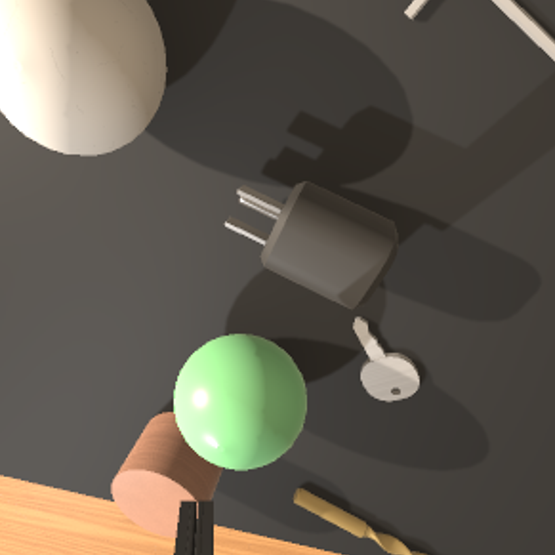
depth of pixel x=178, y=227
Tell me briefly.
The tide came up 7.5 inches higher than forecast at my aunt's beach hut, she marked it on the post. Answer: Close to 7.7 inches.
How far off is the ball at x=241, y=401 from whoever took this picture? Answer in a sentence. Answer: The depth is 6.5 inches.
